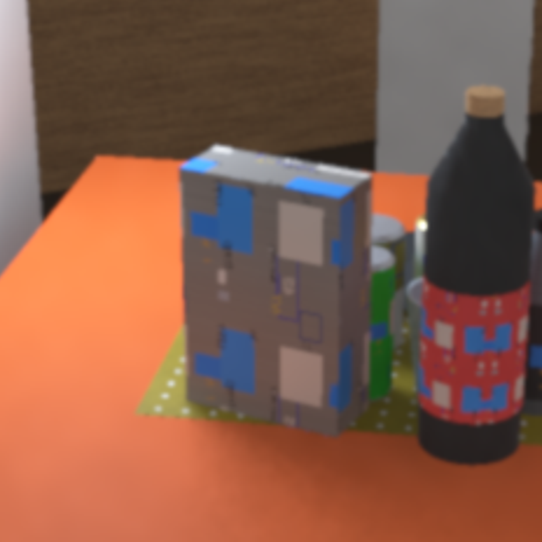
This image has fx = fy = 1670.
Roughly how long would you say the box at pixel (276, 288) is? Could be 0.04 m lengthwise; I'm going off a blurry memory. ~0.23 m
